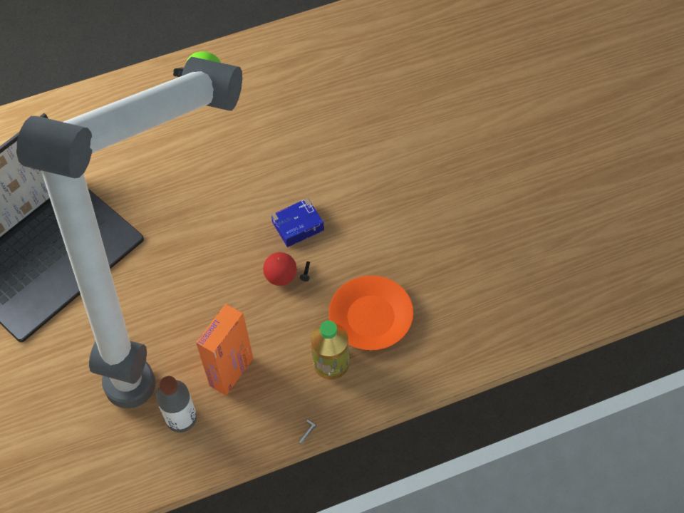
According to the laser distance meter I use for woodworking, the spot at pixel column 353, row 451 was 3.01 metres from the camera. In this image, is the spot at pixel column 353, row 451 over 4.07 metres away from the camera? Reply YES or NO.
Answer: NO
